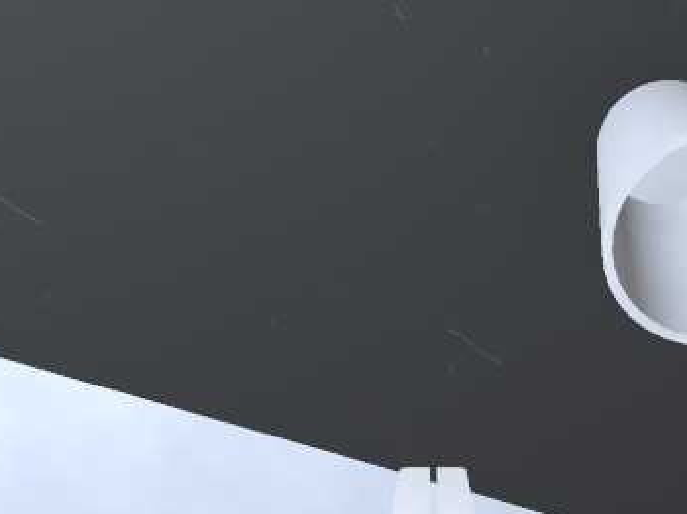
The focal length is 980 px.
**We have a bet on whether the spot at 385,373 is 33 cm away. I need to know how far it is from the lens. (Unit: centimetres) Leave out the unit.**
38

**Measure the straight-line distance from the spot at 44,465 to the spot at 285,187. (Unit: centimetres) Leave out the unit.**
16

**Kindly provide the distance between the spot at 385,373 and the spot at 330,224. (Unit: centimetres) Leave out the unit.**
6

